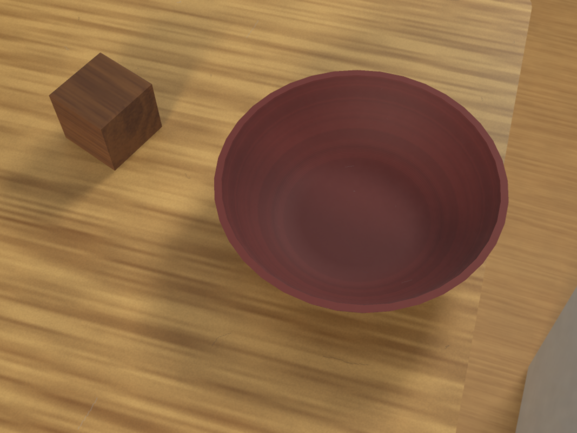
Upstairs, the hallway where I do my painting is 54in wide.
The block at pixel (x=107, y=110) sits 13.7in from the camera.
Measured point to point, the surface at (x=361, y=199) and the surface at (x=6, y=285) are 6.1in apart.
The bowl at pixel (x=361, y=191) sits 14in from the camera.
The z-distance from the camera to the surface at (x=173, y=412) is 12.1in.
